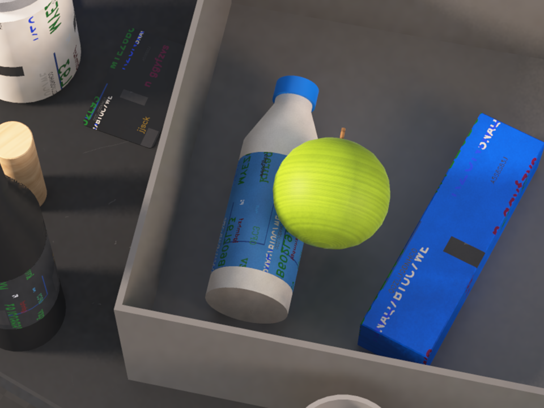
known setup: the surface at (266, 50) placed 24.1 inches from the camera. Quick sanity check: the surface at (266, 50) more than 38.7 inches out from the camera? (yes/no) No
